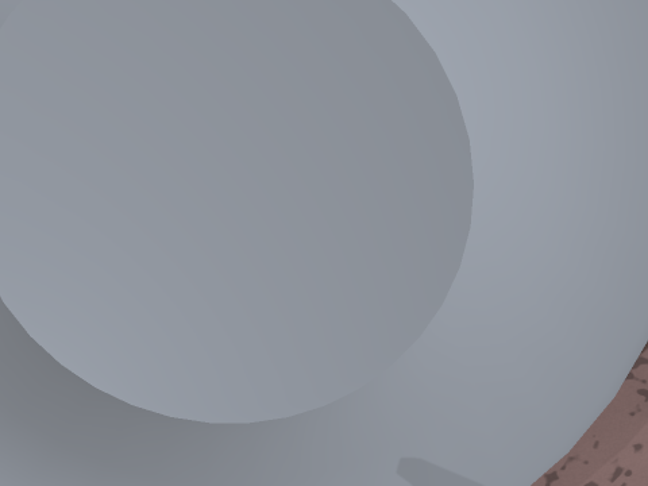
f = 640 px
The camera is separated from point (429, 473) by 186 mm.
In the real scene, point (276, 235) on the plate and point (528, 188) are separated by 67 mm, point to point.
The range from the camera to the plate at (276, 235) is 173 mm.
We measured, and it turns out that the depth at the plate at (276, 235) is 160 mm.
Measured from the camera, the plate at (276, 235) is 160 mm away.
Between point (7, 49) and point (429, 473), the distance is 148 mm.
